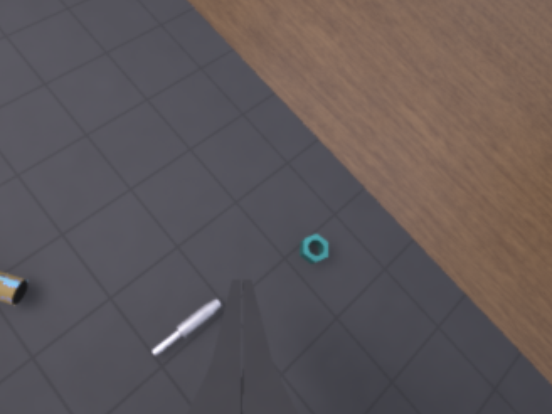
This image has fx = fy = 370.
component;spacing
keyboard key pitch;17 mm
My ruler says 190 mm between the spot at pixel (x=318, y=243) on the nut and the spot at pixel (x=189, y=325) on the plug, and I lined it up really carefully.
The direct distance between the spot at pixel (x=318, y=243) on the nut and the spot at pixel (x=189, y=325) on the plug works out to 190 mm.
